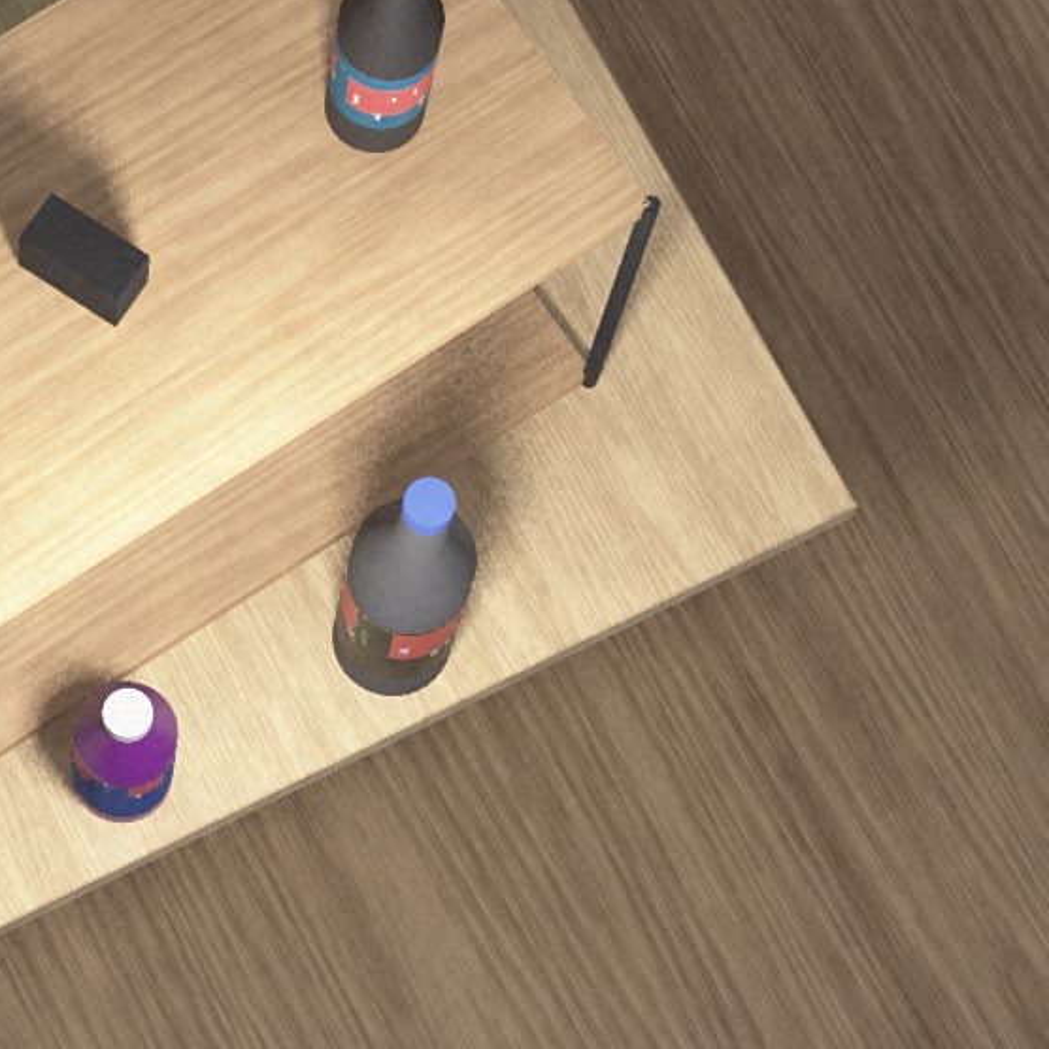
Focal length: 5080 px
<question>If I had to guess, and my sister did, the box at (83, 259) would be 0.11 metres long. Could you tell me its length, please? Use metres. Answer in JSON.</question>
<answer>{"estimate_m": 0.07}</answer>
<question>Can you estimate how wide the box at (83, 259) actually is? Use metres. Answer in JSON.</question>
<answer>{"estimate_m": 0.05}</answer>
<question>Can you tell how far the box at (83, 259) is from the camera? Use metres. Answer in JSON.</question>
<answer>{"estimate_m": 2.91}</answer>
